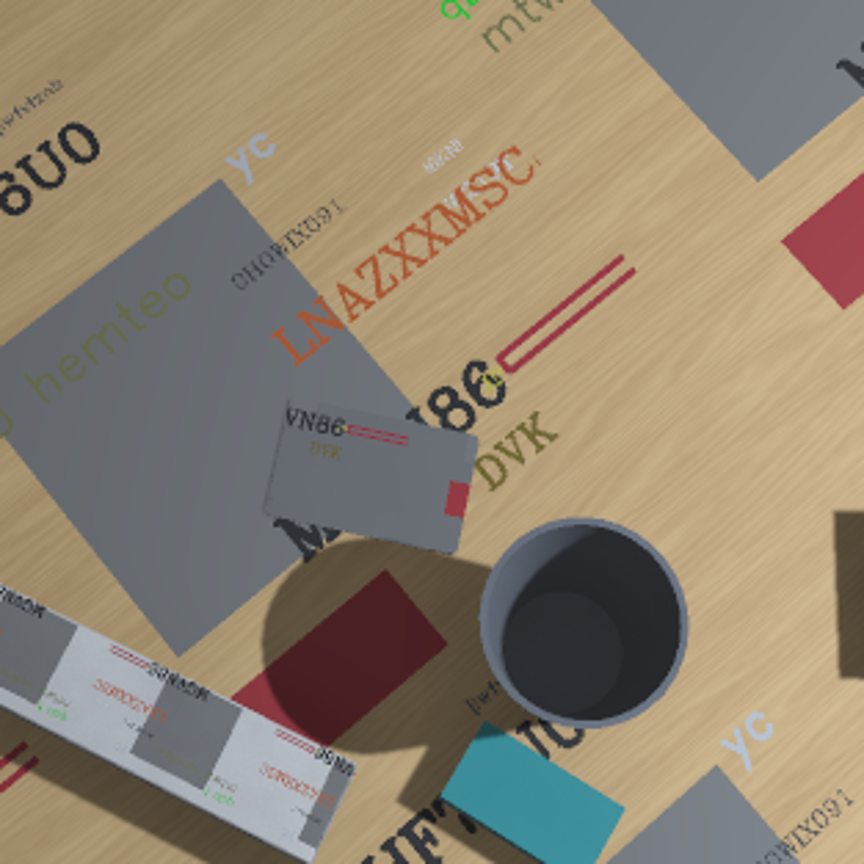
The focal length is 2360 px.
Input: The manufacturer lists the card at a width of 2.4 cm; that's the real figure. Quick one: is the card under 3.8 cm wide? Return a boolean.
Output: true
